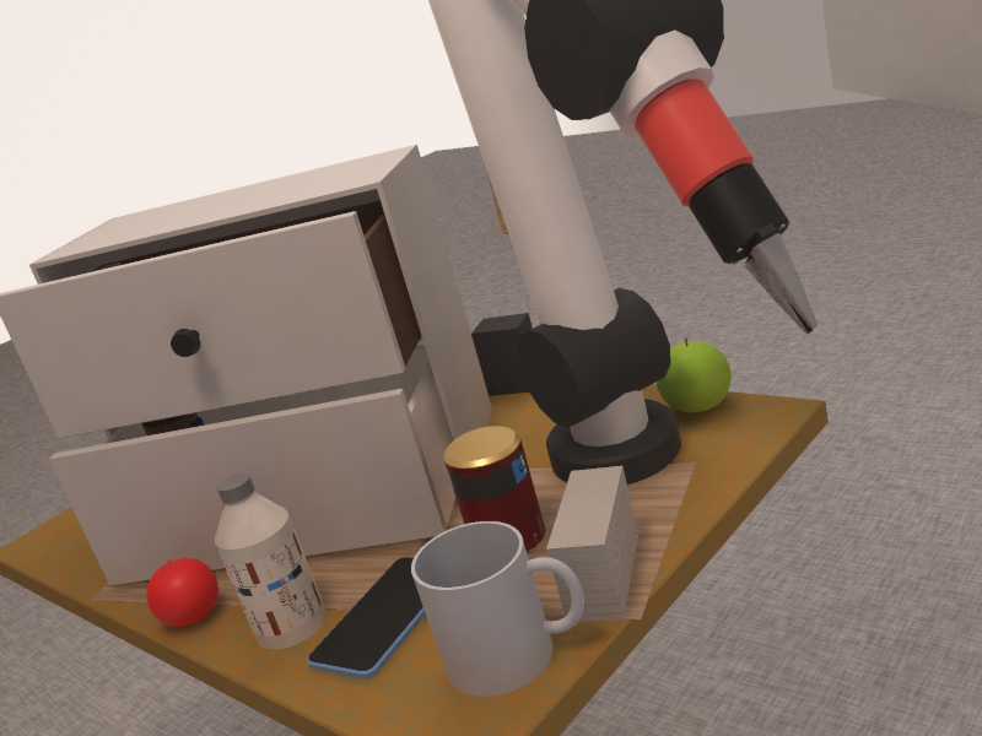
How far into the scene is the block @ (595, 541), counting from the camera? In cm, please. About 77.8 cm
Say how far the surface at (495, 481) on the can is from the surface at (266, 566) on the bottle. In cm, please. About 21.3 cm
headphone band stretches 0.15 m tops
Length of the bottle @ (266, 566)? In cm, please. About 16.5 cm
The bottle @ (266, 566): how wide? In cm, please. About 6.5 cm
